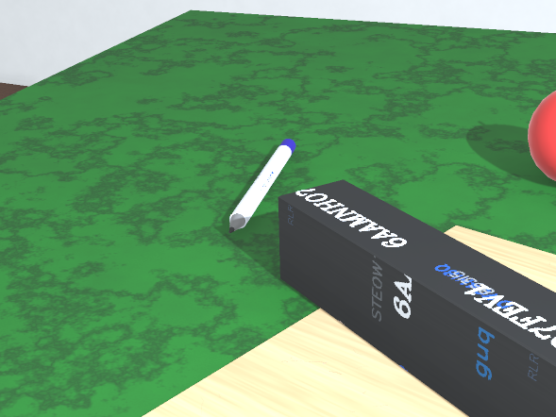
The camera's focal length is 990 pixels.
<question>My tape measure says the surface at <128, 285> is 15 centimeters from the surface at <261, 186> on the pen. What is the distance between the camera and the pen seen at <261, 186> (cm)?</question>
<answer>roughly 71.5 centimeters</answer>
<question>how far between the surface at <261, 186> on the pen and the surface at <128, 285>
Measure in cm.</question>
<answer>15 centimeters</answer>
